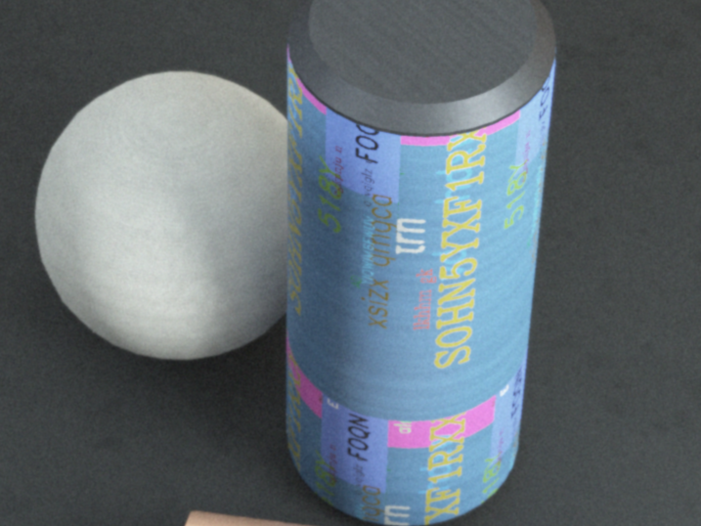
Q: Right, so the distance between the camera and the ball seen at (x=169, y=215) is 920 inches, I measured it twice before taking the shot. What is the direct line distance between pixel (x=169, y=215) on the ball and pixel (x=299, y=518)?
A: 3 inches
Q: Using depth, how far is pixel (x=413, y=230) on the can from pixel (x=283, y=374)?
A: 4.6 inches
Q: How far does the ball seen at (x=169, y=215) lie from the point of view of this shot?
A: That 920 inches doesn't fit this picture. I'd estimate 24.7 inches.
